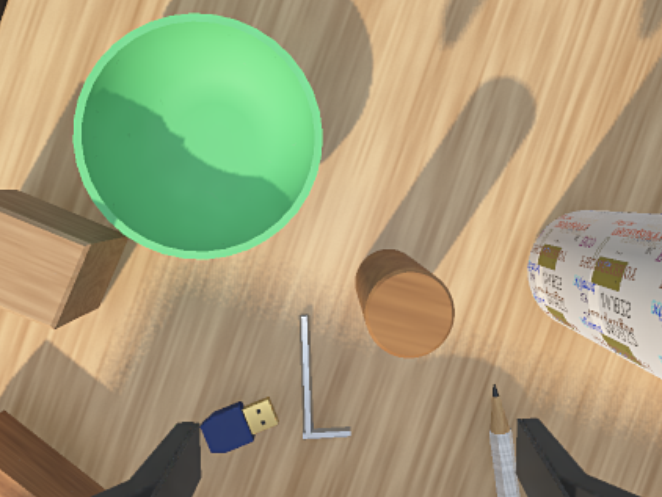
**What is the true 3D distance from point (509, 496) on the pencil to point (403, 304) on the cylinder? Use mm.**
Roughly 127 mm.

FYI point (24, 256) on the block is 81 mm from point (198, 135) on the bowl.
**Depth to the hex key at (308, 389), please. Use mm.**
The camera is 262 mm from the hex key at (308, 389).

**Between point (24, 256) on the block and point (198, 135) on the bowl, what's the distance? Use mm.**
It's 81 mm, as stated.

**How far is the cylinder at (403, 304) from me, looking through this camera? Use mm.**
191 mm from the camera.

